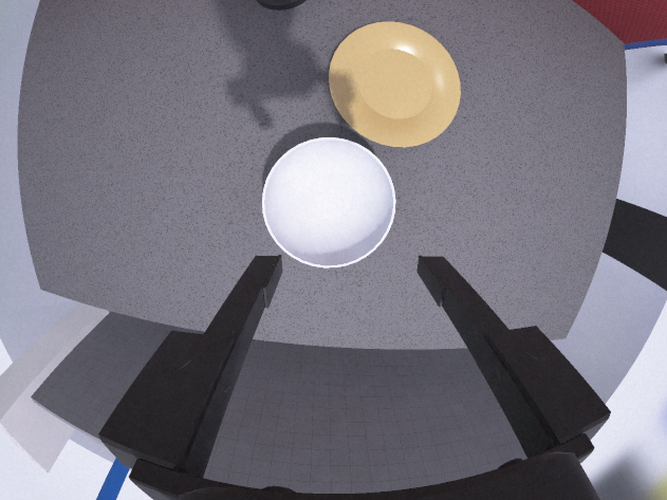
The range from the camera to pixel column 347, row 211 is 39.5 cm.
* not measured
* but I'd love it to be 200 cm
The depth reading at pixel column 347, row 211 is 39.5 cm.
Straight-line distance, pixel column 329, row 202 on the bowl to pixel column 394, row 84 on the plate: 19.5 cm.
